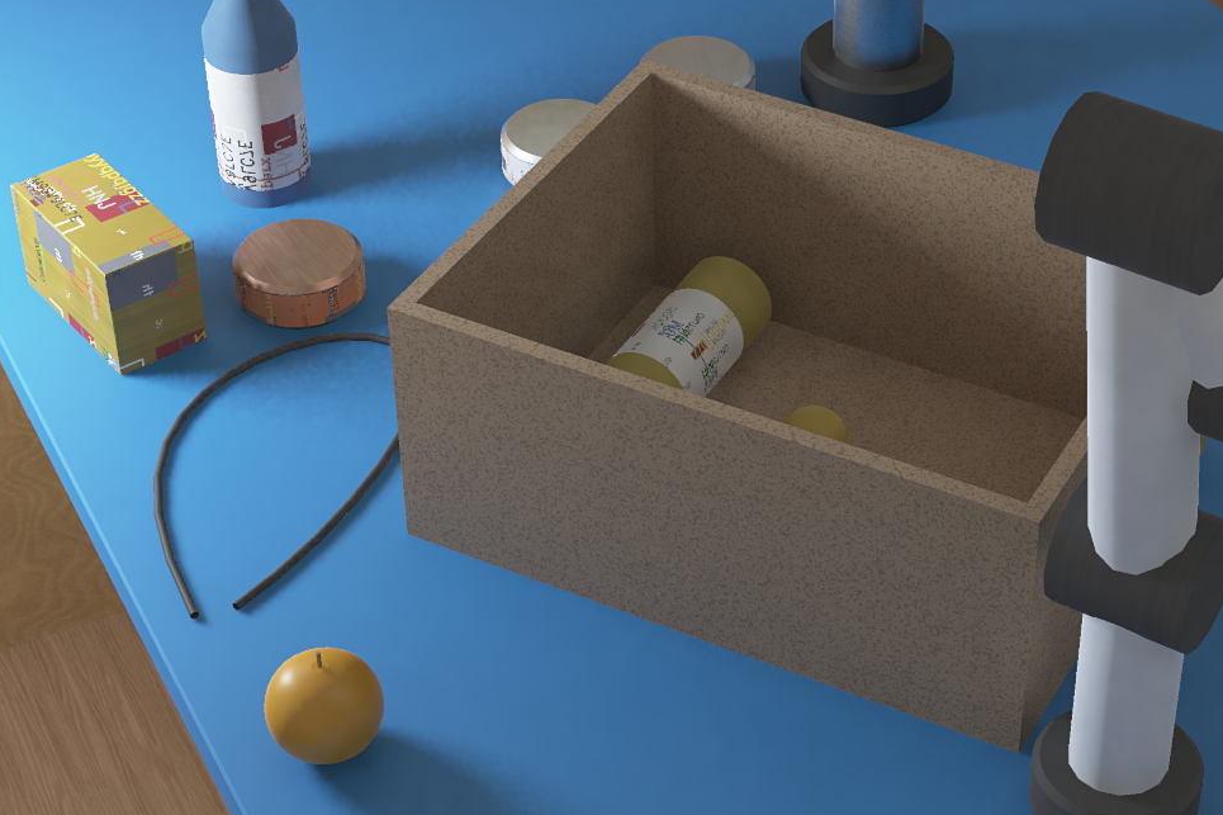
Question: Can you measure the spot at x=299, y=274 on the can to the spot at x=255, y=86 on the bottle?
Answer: Estimated: 0.15m.

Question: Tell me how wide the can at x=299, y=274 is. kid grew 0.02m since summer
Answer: It measures about 0.08m.

